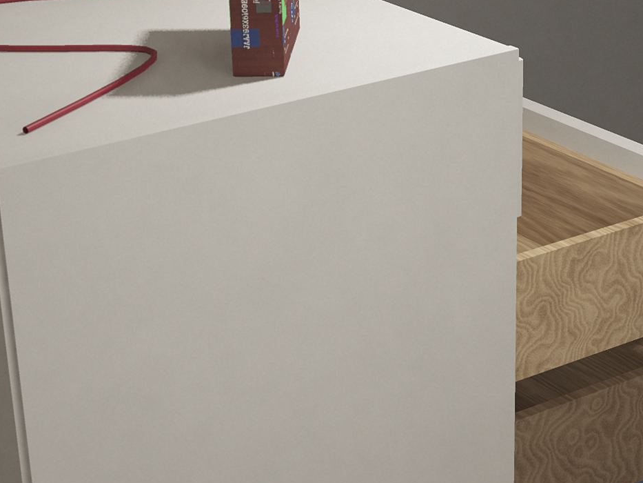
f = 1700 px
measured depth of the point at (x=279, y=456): 87.4 cm
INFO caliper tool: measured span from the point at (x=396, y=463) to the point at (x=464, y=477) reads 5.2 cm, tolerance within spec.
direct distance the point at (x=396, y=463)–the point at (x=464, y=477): 5.2 cm
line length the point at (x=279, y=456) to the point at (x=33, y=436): 14.3 cm
